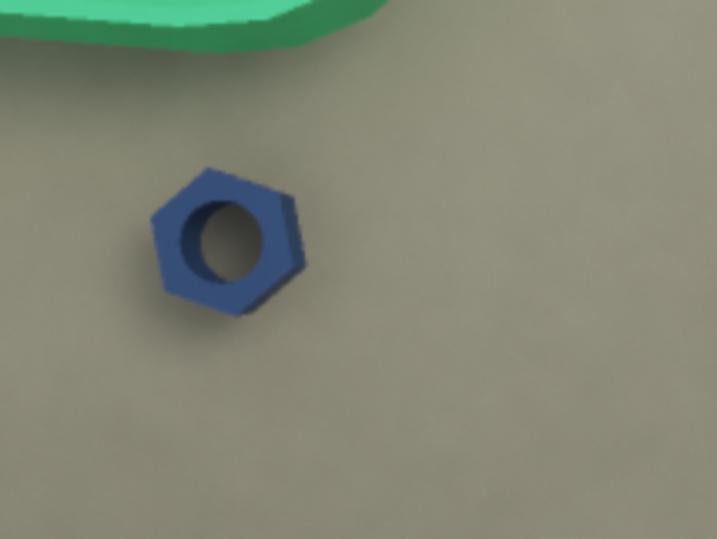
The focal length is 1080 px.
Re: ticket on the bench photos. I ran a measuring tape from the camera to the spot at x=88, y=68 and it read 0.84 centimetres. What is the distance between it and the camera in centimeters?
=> About 23.4 centimetres, going by the photo. Is 0.84 centimetres a typo?
